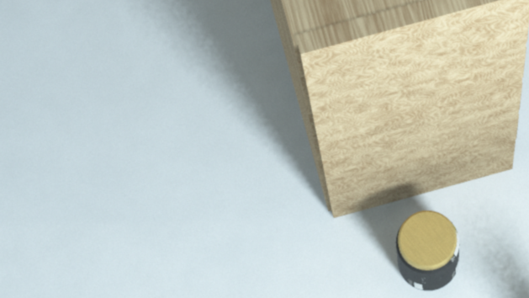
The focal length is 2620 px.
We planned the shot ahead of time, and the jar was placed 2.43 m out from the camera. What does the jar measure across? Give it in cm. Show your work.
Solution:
Distance ≈ 243.0 cm (as stated)
Opposite edges: (396, 250), (458, 250)
Size in the image = 458 − 396 = 62 px
Real size = distance × size in the image / focal length = 243.0 × 62 / 2620 = 5.8 cm
